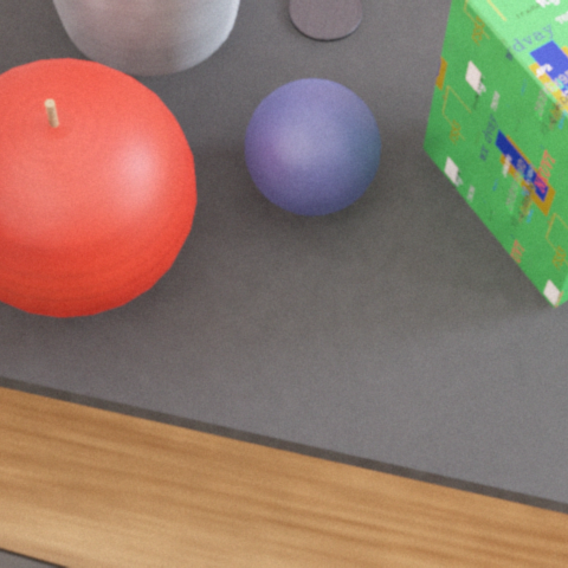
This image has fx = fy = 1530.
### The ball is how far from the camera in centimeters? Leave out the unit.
45.6

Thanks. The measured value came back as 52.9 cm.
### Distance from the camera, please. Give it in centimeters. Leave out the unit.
52.9

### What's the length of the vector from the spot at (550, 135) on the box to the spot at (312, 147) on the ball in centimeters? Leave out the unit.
8.6

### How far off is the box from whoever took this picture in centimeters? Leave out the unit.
49.2

